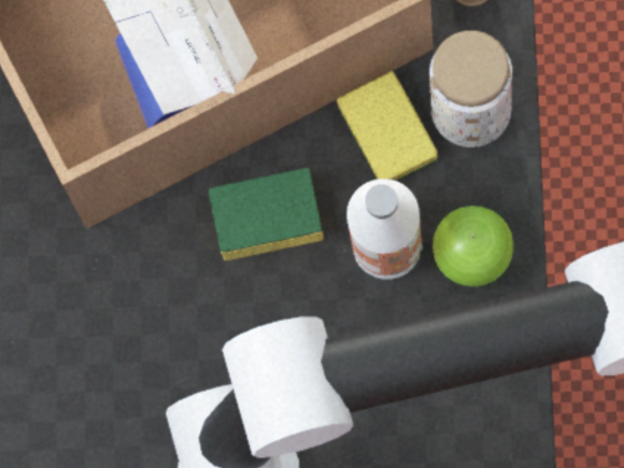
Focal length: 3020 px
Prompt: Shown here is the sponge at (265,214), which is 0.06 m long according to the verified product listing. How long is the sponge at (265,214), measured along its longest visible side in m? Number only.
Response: 0.06

